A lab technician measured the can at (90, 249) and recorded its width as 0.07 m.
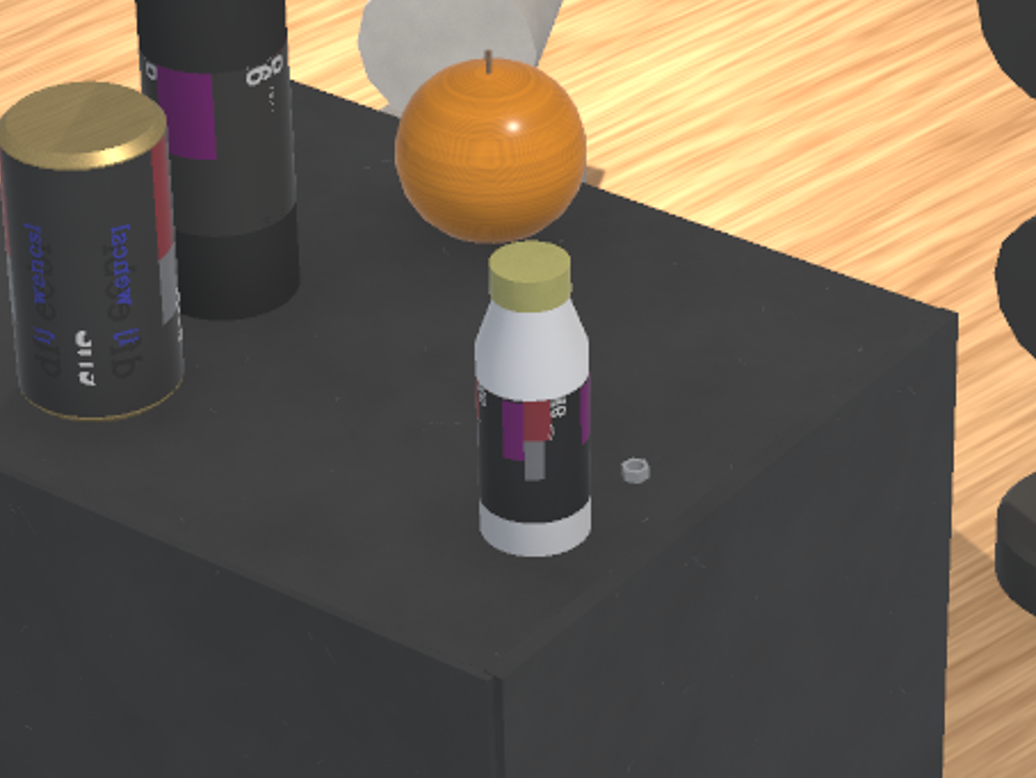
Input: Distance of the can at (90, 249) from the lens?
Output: 1.83 m
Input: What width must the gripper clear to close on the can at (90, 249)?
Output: 0.07 m
